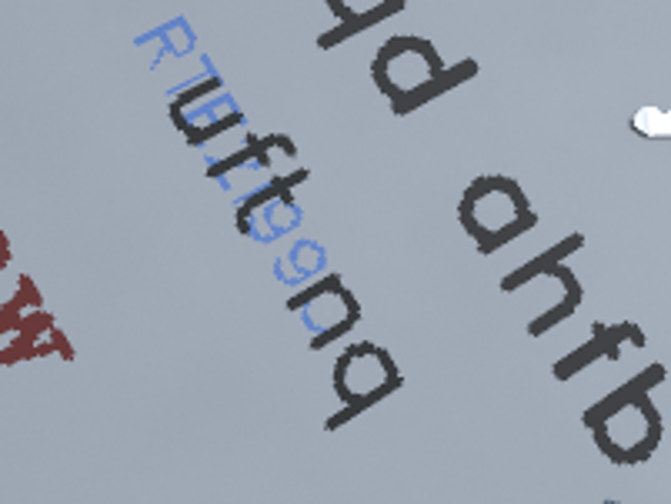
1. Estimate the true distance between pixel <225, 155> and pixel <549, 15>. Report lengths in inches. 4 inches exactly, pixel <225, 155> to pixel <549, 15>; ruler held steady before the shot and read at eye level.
4 inches
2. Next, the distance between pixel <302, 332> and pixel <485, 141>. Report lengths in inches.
2.9 inches
